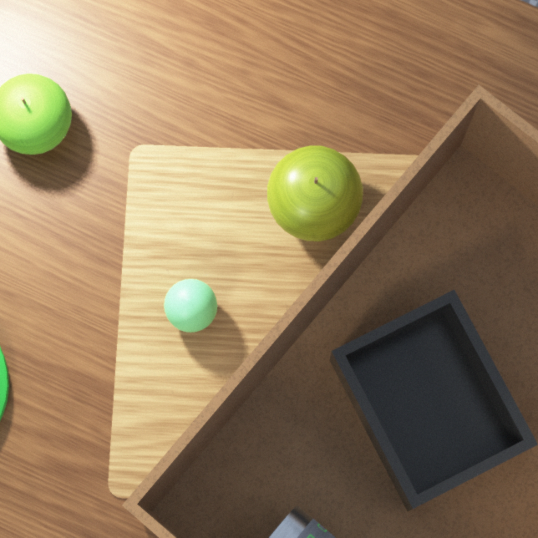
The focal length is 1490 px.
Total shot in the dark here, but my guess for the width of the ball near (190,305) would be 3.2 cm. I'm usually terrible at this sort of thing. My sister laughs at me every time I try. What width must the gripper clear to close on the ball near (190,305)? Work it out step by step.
Distance from the camera ≈ 110.6 cm
Edge pixels: (172, 324), (209, 287)
Size in pixels = √((209 − 172)² + (324 − 287)²) = 52 px
Actual size = distance from the camera × size in pixels ÷ focal length = 110.6 × 52 ÷ 1490 = 3.9 cm
